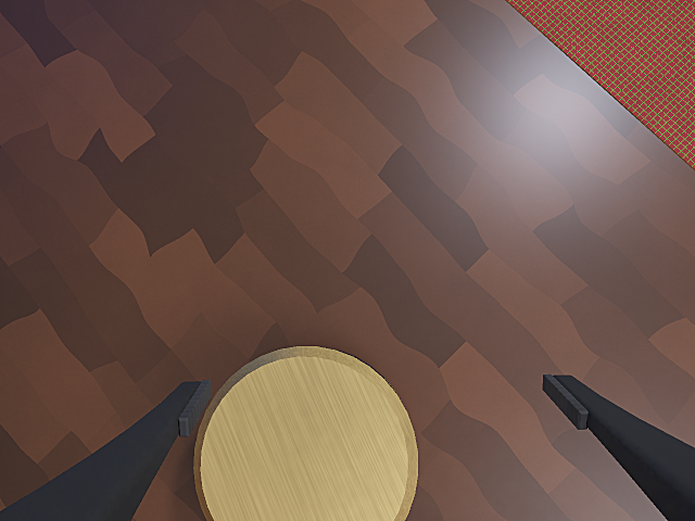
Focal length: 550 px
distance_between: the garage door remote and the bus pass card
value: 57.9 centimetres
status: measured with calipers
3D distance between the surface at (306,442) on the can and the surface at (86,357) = 11.6 centimetres
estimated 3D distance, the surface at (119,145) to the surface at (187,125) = 3.4 centimetres
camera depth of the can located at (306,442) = 20.2 centimetres
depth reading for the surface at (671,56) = 92.7 centimetres
